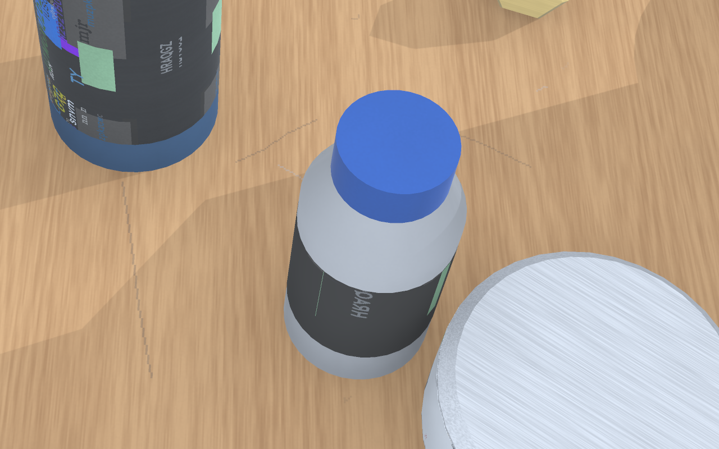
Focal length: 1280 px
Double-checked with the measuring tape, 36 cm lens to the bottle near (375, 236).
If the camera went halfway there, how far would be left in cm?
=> 18 cm
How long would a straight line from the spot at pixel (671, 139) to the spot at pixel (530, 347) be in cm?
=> ~14.1 cm
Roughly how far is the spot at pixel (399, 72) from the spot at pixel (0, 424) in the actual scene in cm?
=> ~20.1 cm
